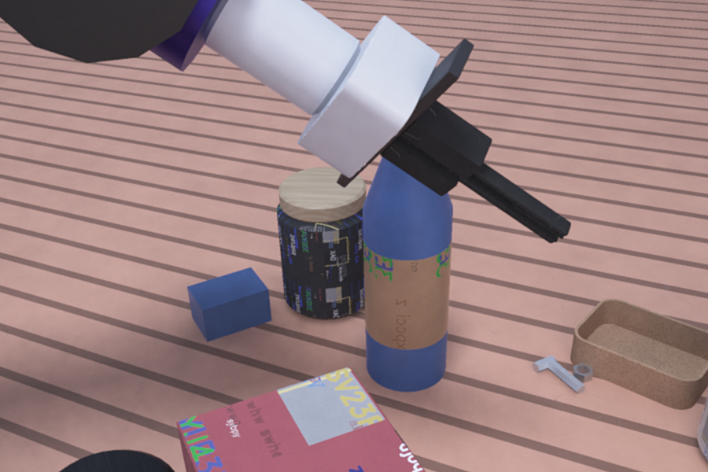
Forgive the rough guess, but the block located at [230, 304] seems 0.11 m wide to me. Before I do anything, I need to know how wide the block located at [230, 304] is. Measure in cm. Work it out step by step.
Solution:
Distance from the camera ~ 65.8 cm
Opposite edges: (192, 315), (268, 292)
Span in the image = sqrt((268 - 192)**2 + (315 - 292)**2) = 79 px
Focal length ~ 810 px
Actual span = distance from the camera * span in the image / focal length = 65.8 * 79 / 810 = 6.4 cm
